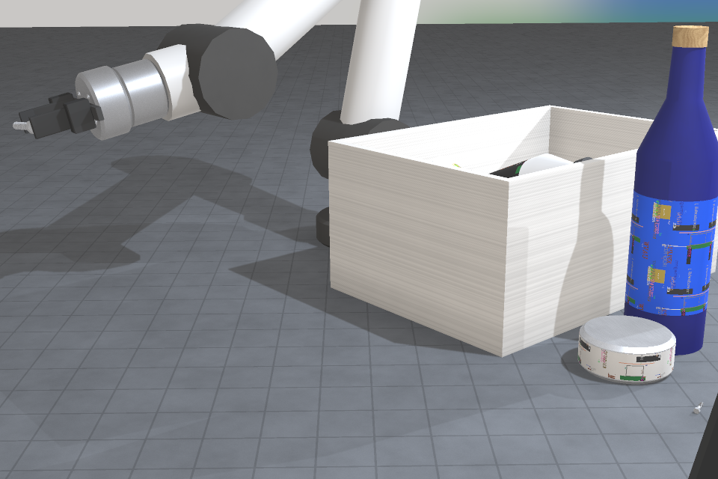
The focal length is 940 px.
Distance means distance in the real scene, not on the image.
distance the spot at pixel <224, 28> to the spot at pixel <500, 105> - 57.3 inches
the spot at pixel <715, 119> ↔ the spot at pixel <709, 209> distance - 55.7 inches
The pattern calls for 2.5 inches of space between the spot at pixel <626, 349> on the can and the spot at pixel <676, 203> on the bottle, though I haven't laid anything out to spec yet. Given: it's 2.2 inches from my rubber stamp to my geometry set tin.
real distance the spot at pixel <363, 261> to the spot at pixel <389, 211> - 3.1 inches
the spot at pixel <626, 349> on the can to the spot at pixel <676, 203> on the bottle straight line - 5.6 inches
